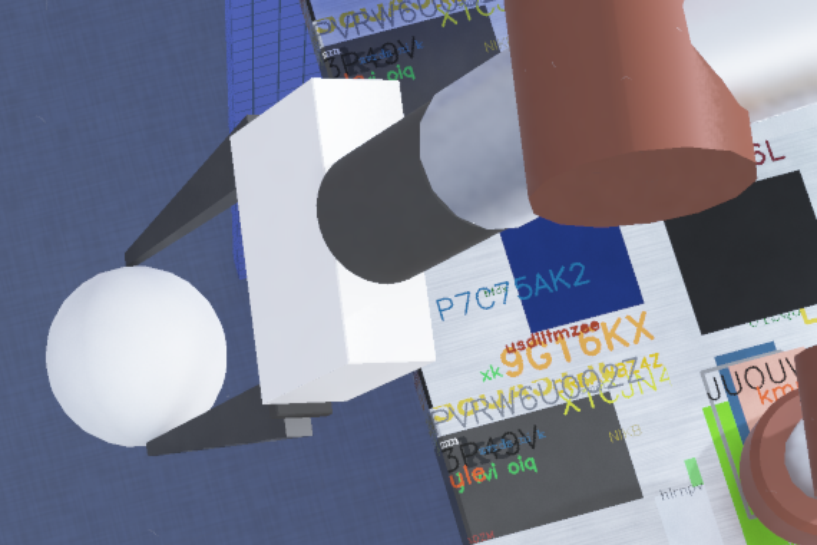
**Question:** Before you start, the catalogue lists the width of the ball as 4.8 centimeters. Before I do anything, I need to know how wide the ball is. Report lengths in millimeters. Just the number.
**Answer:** 48

